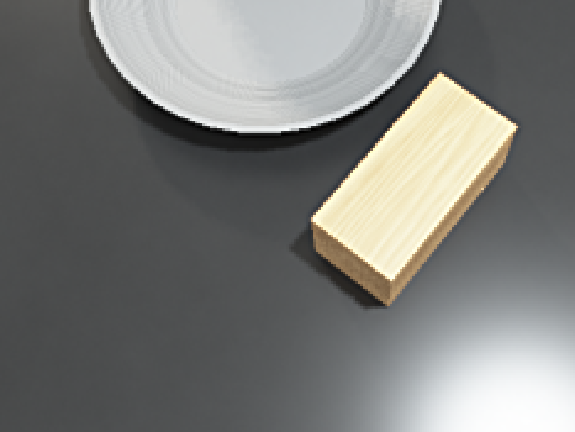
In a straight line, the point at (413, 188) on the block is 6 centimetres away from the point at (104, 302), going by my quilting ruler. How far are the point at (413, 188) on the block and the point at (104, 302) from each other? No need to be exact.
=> 6 centimetres.
